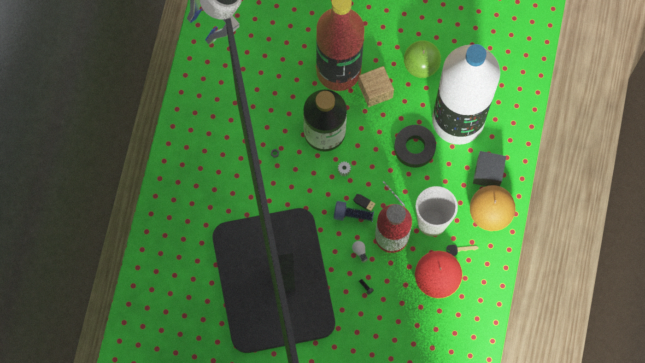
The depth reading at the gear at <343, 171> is 263 cm.
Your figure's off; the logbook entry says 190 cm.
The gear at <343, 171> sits 190 cm from the camera.
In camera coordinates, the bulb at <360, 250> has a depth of 187 cm.
